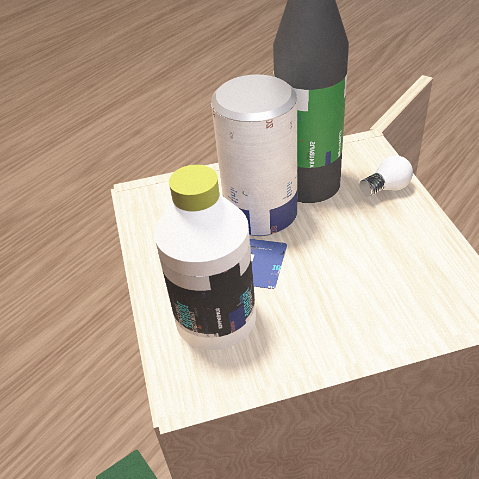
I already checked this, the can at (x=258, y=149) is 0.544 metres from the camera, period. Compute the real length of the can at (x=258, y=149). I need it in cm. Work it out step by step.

Depth ≈ 54.4 cm (from the question)
Opposite edges: (253, 74), (255, 235)
Apparent span = √((255 − 253)² + (235 − 74)²) = 161 px
Focal length ≈ 590 px
Real span = depth × apparent span / focal length = 54.4 × 161 / 590 = 14.8 cm
